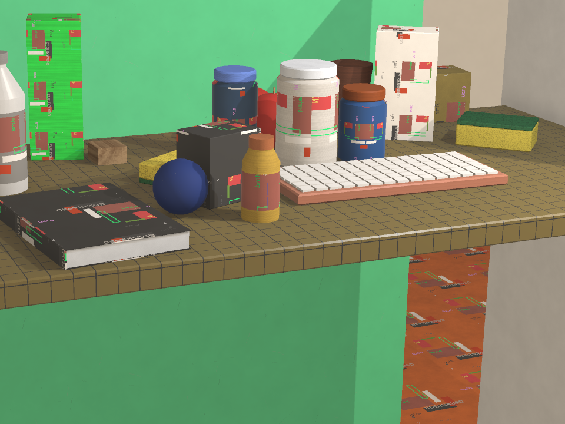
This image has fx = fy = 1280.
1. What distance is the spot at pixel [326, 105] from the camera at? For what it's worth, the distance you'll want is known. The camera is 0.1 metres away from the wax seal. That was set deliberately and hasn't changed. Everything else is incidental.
Roughly 1.7 metres.
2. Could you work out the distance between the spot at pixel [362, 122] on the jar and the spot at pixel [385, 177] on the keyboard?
Roughly 0.13 metres.
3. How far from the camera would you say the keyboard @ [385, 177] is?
Roughly 1.64 metres.
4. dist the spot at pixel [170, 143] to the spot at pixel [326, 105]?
Roughly 0.27 metres.
